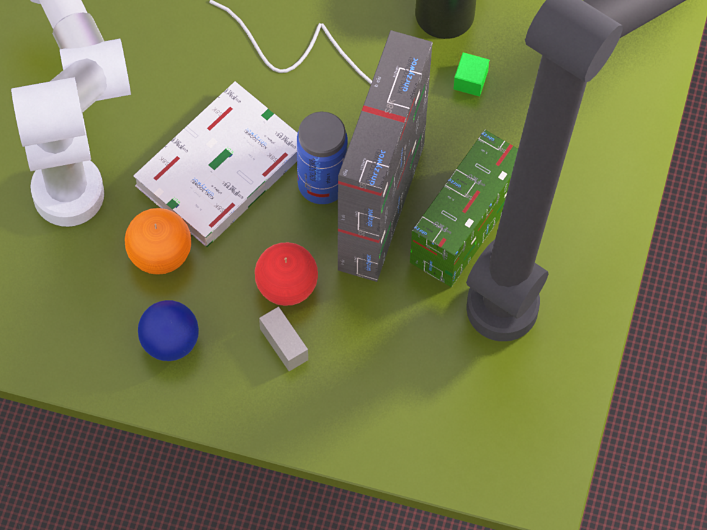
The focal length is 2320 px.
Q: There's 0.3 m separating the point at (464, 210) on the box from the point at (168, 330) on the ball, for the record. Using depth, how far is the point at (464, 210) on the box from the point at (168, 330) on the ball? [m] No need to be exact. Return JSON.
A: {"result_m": 0.3}
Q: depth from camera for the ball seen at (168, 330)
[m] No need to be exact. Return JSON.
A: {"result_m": 2.2}
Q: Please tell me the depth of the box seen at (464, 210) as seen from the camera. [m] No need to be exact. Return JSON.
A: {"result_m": 2.2}
